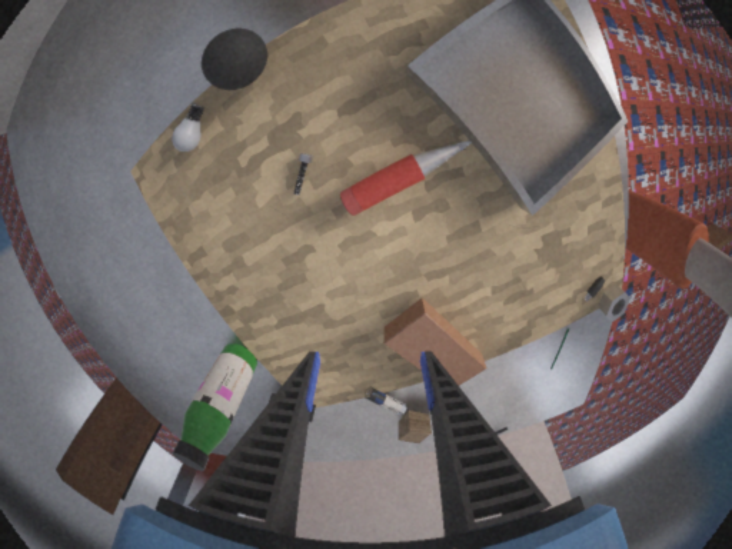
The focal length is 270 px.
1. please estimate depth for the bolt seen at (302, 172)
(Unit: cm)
~16.5 cm
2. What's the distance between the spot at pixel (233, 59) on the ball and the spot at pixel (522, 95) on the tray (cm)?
~18 cm
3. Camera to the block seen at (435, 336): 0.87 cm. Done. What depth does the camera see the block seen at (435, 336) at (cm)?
I think there's been a mix-up: it looks like 20.4 cm, not 0.87 cm.
